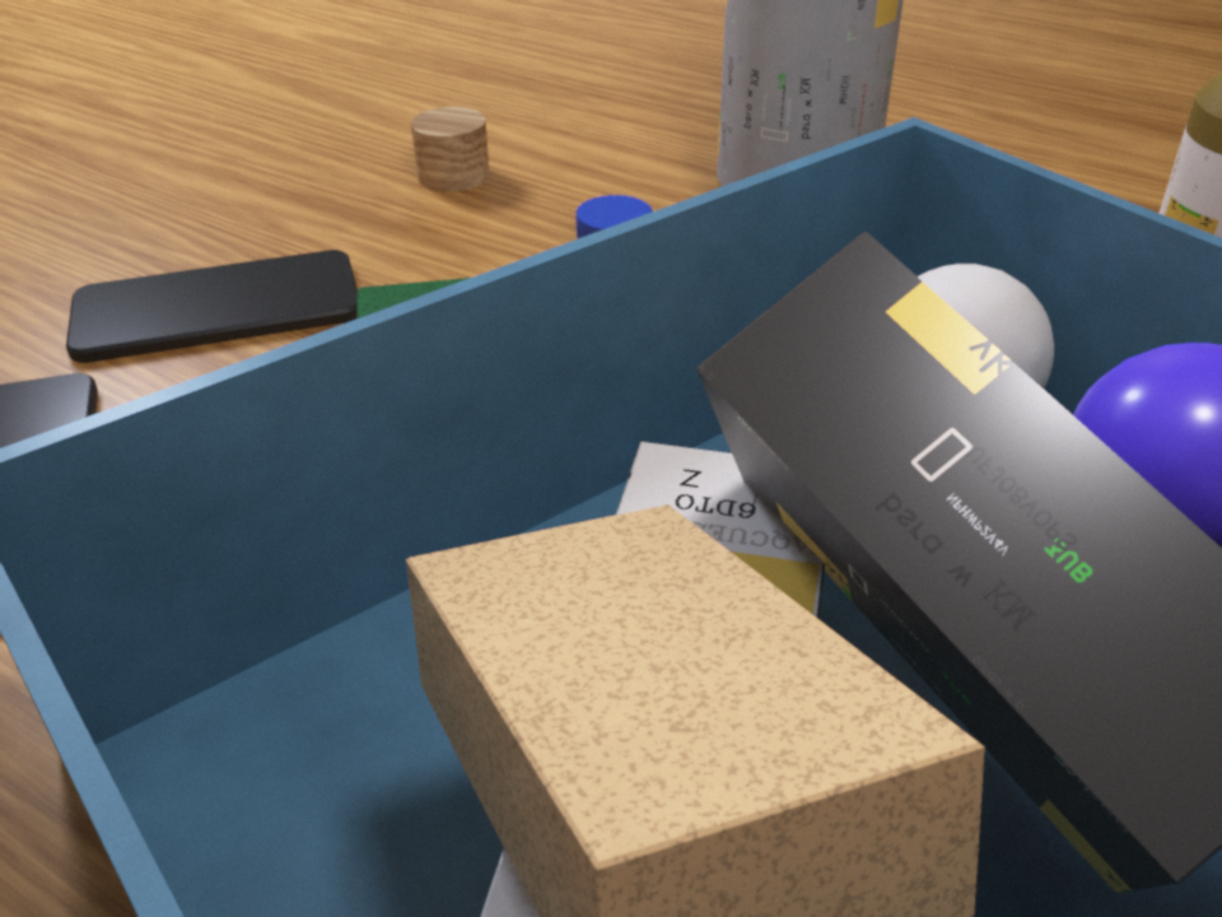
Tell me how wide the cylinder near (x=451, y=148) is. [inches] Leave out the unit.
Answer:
1.7
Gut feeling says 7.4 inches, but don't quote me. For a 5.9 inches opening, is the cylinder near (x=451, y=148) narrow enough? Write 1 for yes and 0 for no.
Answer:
1
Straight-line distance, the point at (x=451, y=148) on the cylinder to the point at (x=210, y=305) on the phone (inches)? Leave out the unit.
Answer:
7.3
